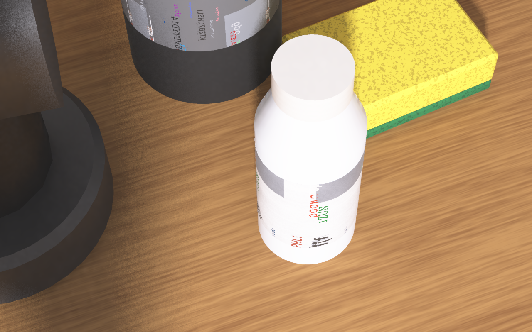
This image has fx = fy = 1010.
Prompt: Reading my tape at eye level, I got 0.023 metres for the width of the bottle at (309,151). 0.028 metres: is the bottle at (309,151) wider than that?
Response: No

